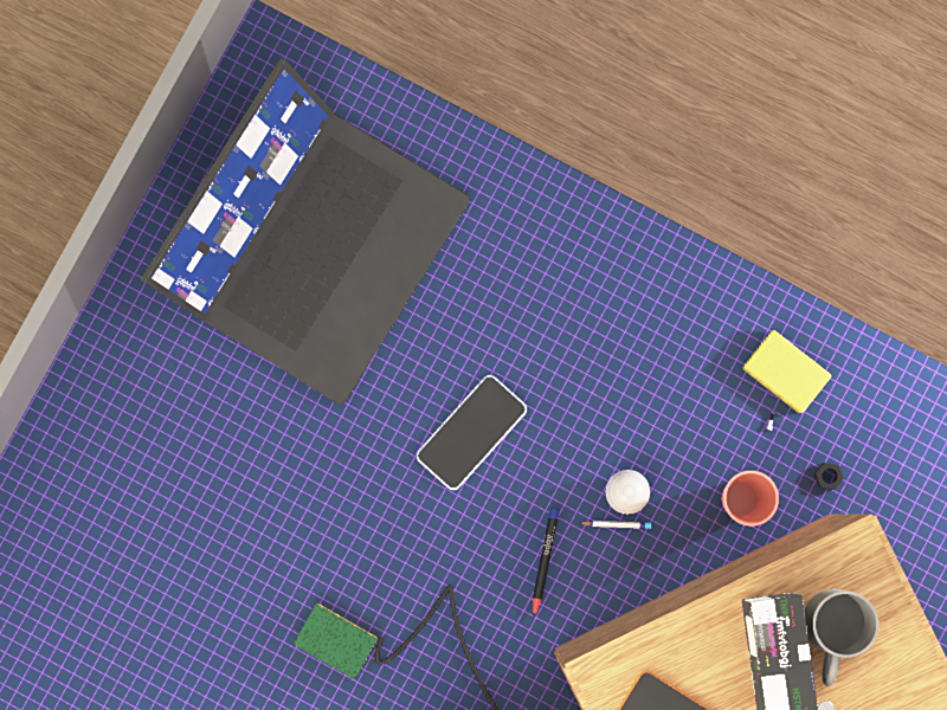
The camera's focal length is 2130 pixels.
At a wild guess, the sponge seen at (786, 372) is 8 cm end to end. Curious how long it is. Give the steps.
Depth ≈ 275.0 cm
Edges: (756, 348), (815, 394)
Span in the image = √((815 - 756)² + (394 - 348)²) = 75 px
Physical span = depth · span in the image / focal length = 275.0 · 75 / 2130 = 9.7 cm
